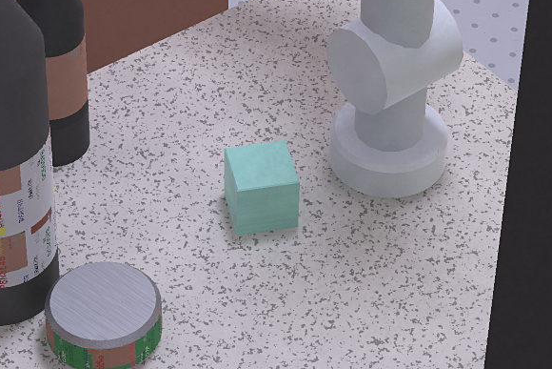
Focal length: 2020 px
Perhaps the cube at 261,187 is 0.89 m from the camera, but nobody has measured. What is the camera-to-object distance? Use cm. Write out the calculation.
True span ≈ 6.1 cm
Endpoints: (224, 192), (299, 182)
Span in the image = √((299 − 224)² + (192 − 182)²) = 76 px
Distance = focal length × true span ÷ span in the image = 2020 × 6.1 ÷ 76 = 162.1 cm
